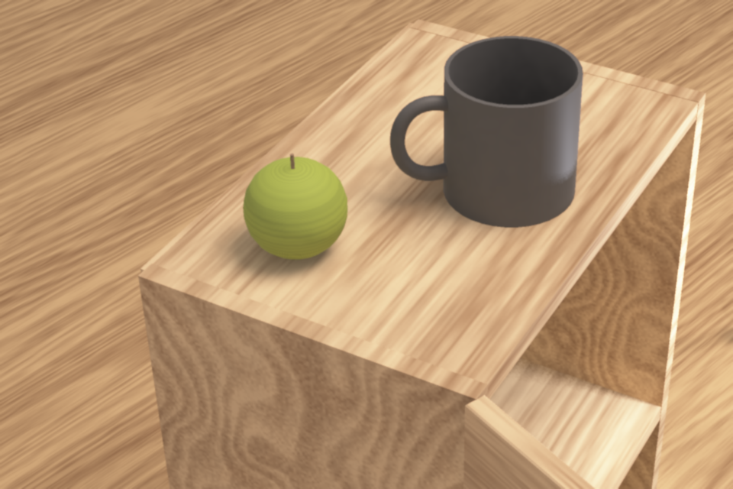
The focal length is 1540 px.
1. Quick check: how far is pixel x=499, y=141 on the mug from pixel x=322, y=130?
Roughly 7in in a straight line.
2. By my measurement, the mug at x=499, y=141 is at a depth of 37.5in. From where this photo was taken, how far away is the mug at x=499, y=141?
It's 37.5in away.
